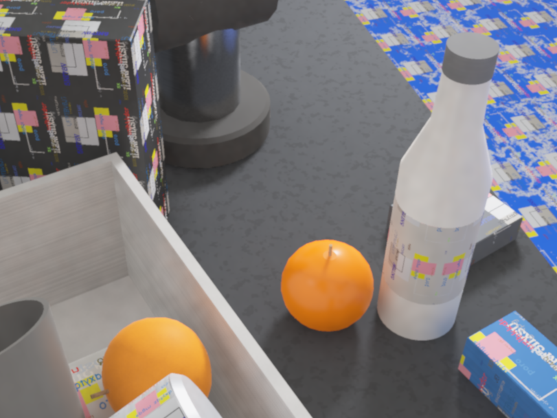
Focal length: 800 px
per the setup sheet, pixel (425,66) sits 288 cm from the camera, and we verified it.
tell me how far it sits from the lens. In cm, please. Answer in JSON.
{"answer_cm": 288}
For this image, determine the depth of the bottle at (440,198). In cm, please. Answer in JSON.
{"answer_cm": 56.6}
